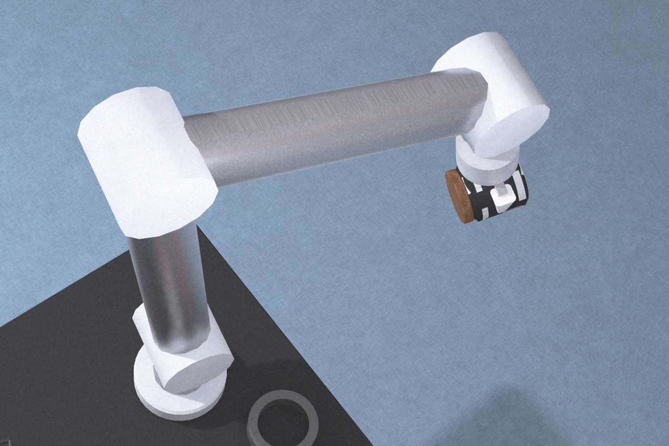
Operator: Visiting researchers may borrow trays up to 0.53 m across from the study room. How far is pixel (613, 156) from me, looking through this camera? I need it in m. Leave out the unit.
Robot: 2.87
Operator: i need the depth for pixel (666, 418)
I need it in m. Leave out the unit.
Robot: 2.57
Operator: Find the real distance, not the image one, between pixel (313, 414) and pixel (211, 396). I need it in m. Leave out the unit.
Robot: 0.15
